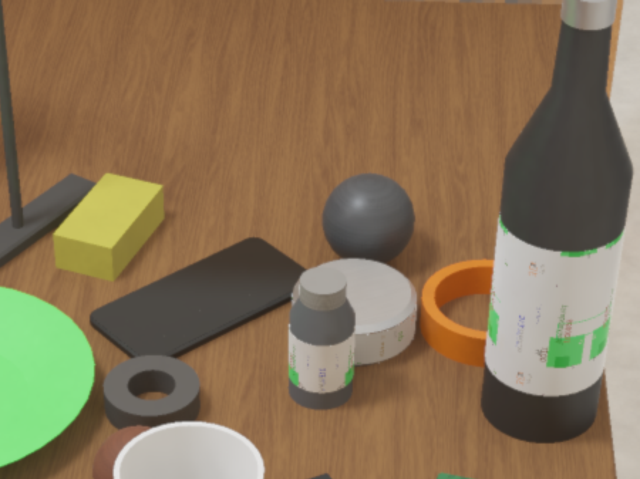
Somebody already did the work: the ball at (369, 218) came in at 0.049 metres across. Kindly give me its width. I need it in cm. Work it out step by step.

Actual size = 4.9 cm (your figure)
No estimate is needed, so the answer is 4.9 cm.
